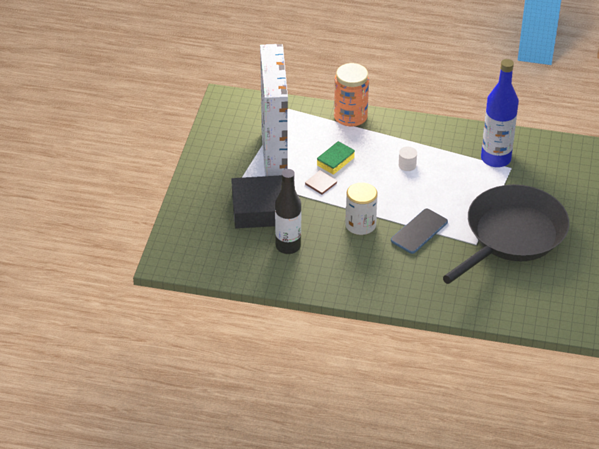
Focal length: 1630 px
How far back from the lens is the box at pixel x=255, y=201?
3.9 m

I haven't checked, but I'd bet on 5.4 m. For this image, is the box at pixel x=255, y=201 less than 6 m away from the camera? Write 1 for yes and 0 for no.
1

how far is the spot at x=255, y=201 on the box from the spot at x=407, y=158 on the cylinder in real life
0.4 m

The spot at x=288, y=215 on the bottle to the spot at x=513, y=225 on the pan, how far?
0.6 m

